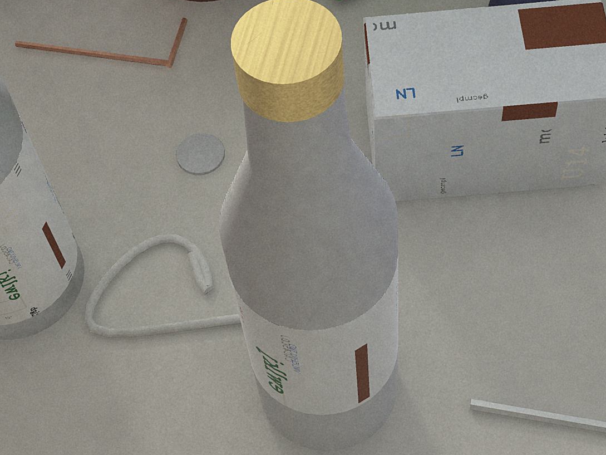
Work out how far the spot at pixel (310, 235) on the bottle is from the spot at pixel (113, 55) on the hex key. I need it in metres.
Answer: 0.284
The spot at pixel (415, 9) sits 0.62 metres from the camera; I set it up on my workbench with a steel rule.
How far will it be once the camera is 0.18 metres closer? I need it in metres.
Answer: 0.44
